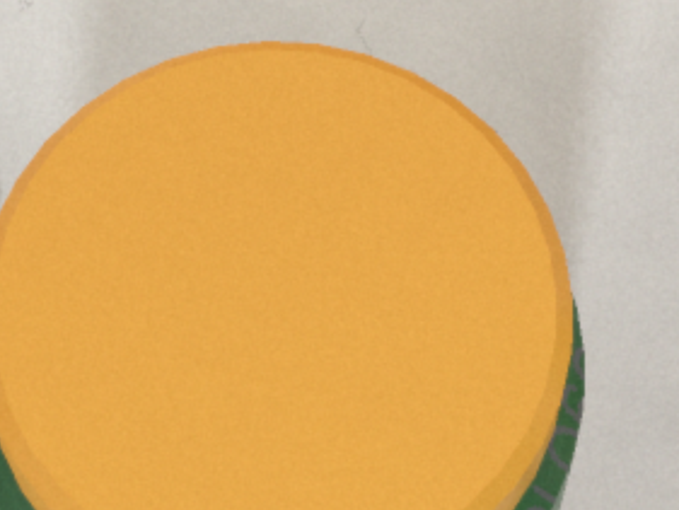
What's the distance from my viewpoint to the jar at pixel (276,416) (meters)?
0.34
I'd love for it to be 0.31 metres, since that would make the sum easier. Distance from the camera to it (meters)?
0.34
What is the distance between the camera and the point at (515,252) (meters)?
0.347
